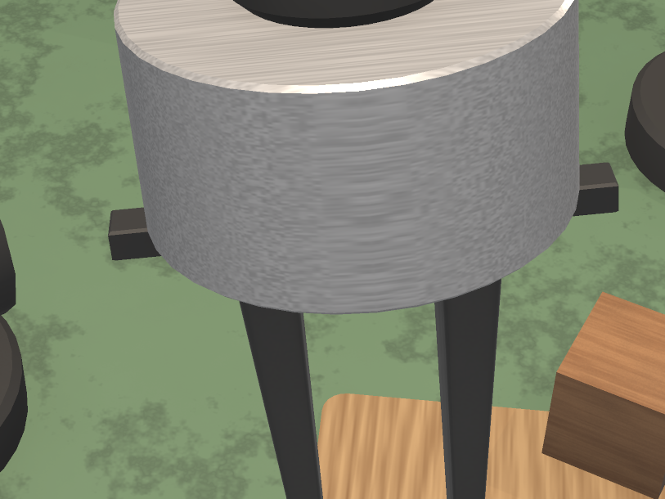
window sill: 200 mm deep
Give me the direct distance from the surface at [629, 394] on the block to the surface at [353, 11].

about 510 mm

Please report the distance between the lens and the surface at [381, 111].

about 245 mm

